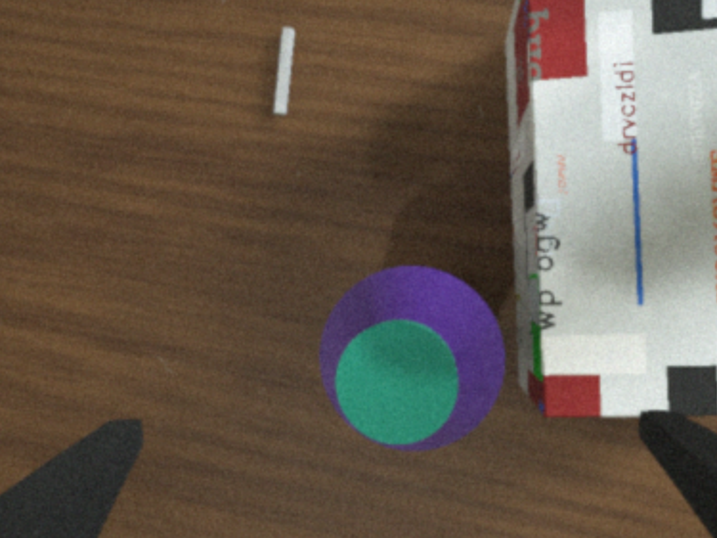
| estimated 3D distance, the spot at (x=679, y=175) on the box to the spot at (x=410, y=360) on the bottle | 149 mm |
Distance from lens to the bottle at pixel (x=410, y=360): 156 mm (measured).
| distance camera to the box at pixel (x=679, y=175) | 242 mm |
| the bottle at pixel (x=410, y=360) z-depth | 156 mm |
